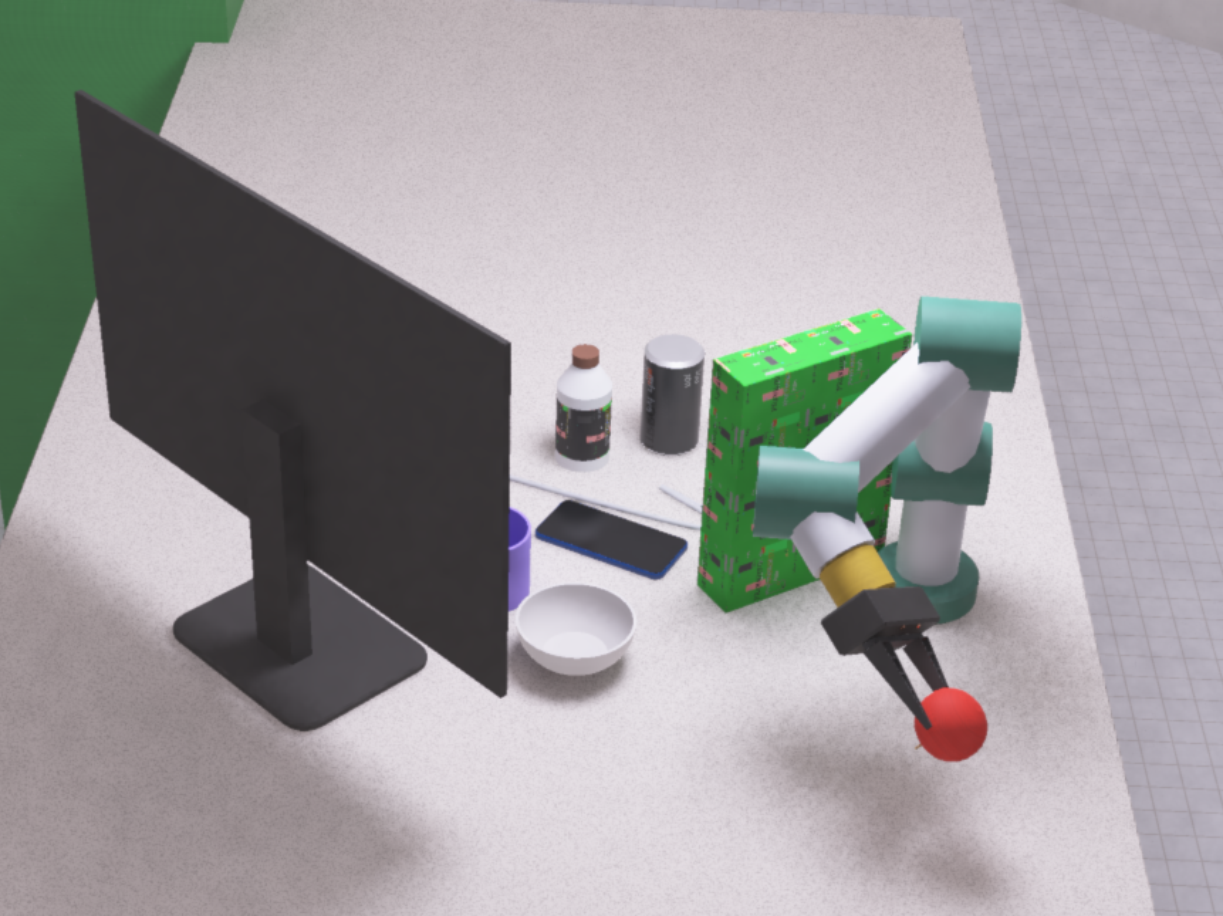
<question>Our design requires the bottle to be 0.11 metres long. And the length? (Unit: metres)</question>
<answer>Around 0.14 metres</answer>
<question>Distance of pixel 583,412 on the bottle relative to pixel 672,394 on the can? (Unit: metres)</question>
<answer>Around 0.1 metres</answer>
